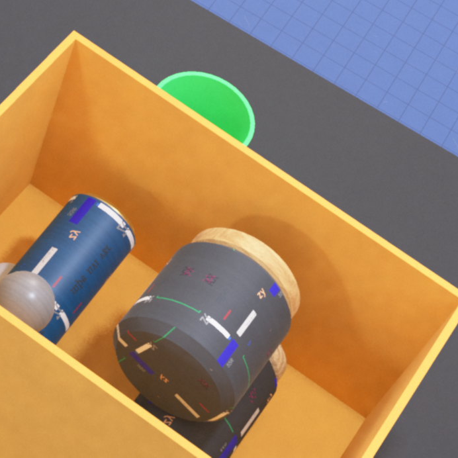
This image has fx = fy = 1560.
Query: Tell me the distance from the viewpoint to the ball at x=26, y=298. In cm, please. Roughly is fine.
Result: 94
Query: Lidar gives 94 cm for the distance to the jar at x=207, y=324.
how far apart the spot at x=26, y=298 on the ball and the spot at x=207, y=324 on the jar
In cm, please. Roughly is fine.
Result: 11
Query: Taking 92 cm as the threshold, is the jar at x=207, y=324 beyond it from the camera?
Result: yes
